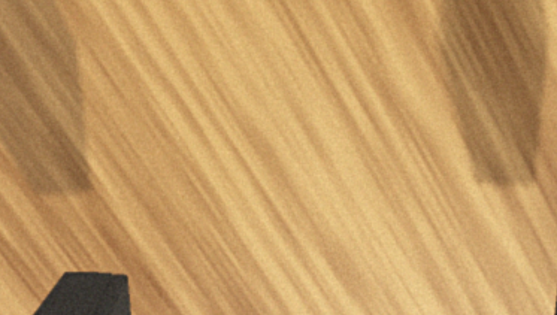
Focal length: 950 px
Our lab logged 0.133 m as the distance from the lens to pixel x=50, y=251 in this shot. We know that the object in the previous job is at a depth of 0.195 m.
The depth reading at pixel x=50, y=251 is 0.133 m.
